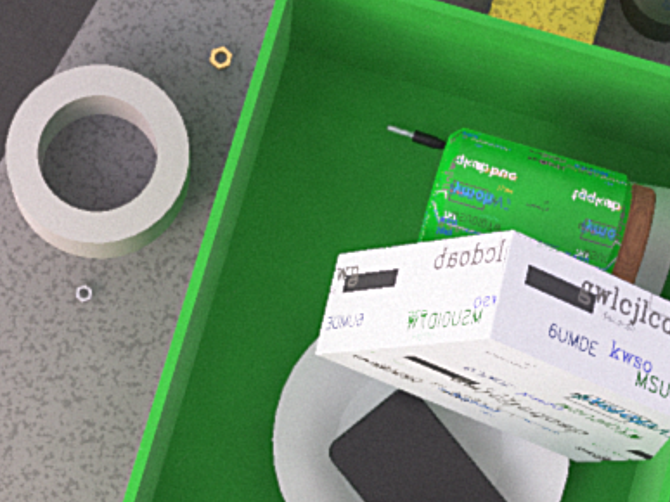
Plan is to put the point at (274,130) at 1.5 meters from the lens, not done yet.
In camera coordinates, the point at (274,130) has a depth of 1.9 meters.
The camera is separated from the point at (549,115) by 1.9 meters.
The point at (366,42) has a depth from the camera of 1.8 meters.
